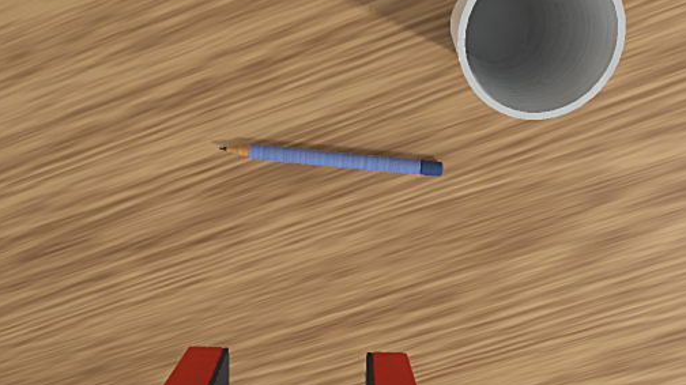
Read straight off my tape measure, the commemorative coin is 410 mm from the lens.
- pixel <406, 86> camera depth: 388 mm.
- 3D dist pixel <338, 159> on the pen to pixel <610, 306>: 206 mm.
